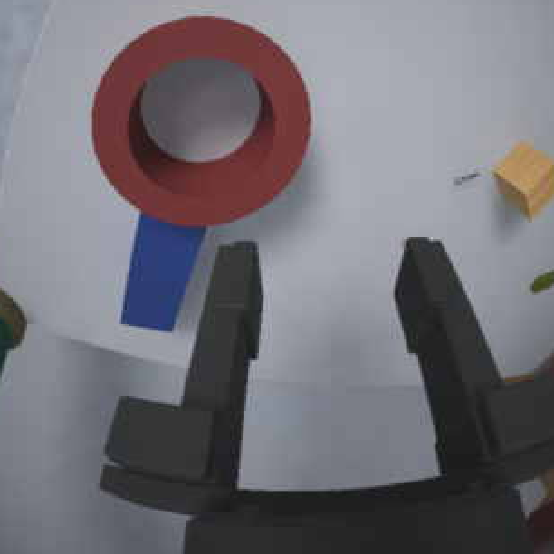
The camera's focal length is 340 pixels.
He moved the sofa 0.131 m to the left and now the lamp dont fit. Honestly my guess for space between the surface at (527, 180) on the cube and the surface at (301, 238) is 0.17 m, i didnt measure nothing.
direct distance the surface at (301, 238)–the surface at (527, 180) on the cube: 0.217 m
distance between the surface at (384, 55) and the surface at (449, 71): 0.062 m
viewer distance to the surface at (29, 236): 0.223 m
